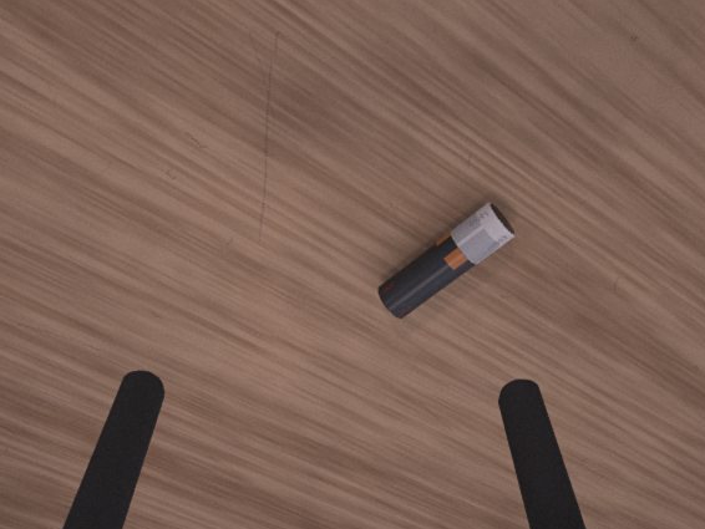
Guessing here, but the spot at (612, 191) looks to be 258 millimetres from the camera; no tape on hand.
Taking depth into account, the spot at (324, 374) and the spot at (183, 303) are 63 millimetres apart.
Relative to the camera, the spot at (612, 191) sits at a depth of 215 millimetres.
